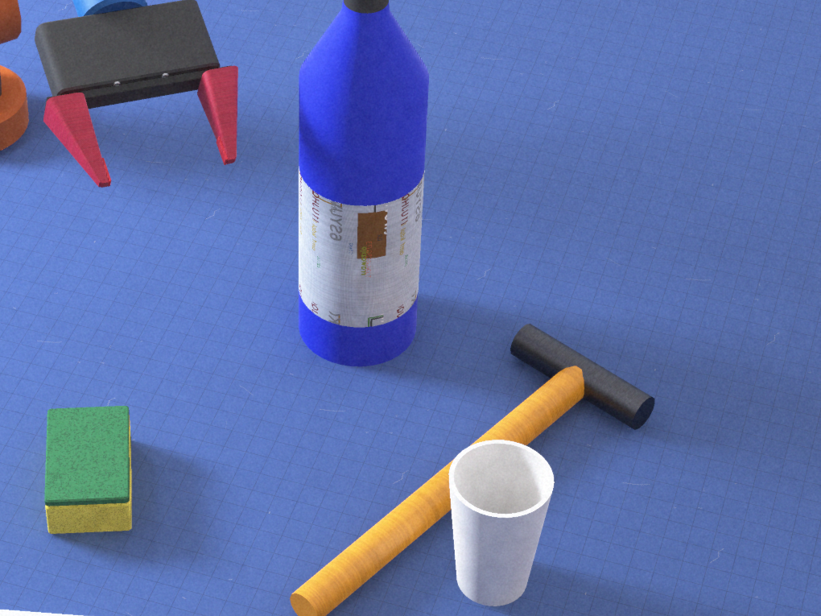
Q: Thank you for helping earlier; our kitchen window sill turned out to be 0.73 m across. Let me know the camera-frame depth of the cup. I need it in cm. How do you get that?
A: Actual span ~ 11.1 cm
Edges: (501, 440), (501, 605)
Apparent span = 605 - 440 = 165 px
Focal length ~ 2200 px
Depth = focal length * actual span / apparent span = 2200 * 11.1 / 165 = 148.0 cm
